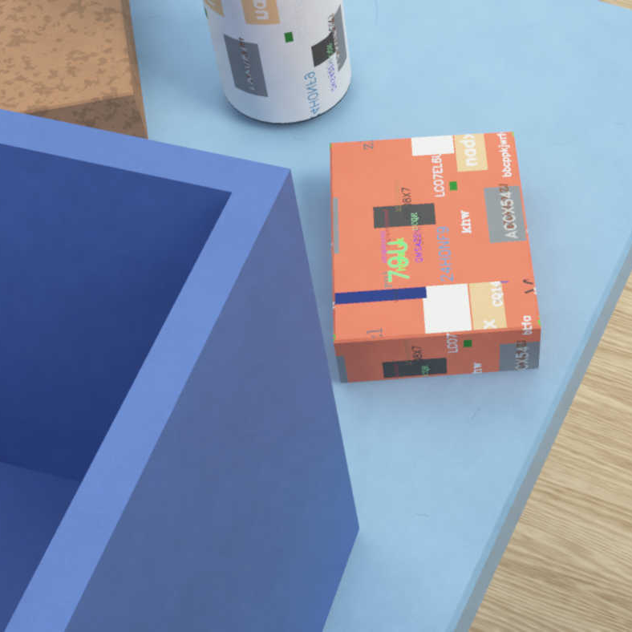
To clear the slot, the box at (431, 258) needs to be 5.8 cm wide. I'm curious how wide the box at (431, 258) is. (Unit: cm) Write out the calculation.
Distance from the camera: about 42.5 cm
Endpoints: (332, 263), (529, 249)
Apparent span = sqrt((529 - 332)^2 + (263 - 249)^2) = 197 px
Focal length: about 1220 px
True span = distance from the camera * apparent span / focal length = 42.5 * 197 / 1220 = 6.9 cm
